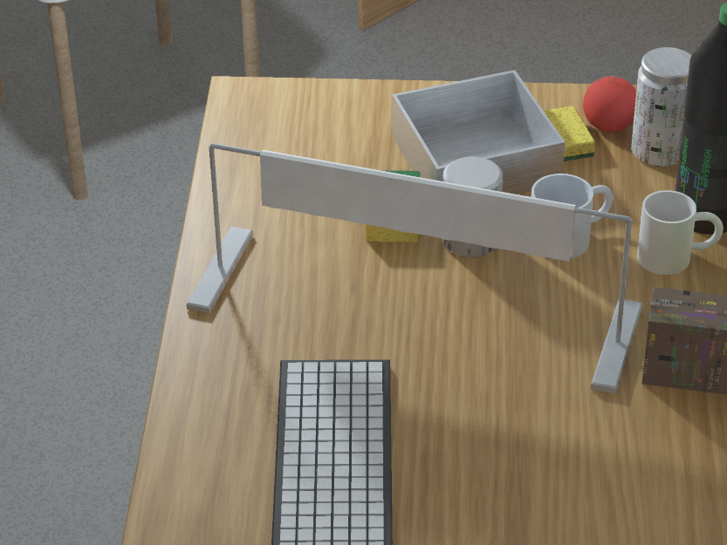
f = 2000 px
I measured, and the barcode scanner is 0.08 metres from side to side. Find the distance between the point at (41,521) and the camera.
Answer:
Along the camera's viewing axis, the point at (41,521) is 3.13 metres out.
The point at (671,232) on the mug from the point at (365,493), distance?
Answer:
The vector from the point at (671,232) on the mug to the point at (365,493) has a length of 0.54 metres.
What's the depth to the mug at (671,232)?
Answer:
The range from the camera to the mug at (671,232) is 2.45 metres.
